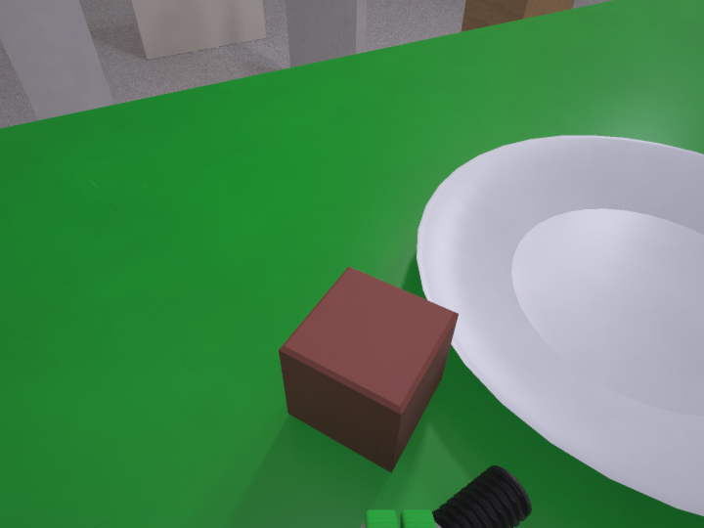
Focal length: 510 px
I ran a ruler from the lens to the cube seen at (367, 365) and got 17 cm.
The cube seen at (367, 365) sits 17 cm from the camera.
